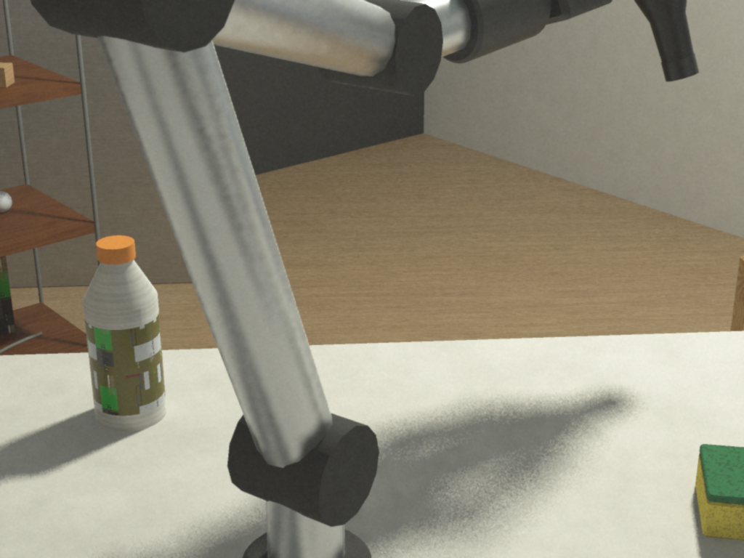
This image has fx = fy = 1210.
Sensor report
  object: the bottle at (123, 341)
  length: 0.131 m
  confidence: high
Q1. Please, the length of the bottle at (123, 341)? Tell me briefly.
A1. It's 0.131 m long.

